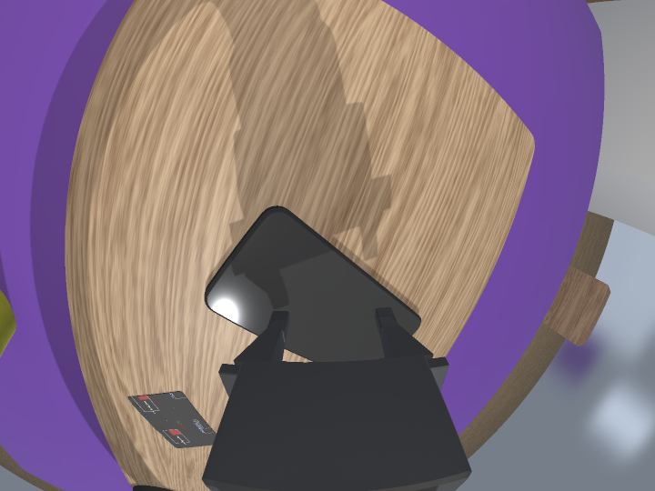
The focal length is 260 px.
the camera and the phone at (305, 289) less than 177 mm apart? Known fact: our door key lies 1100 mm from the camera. yep
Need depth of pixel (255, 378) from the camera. 72 mm
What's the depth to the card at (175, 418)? 157 mm
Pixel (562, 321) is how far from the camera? 863 mm
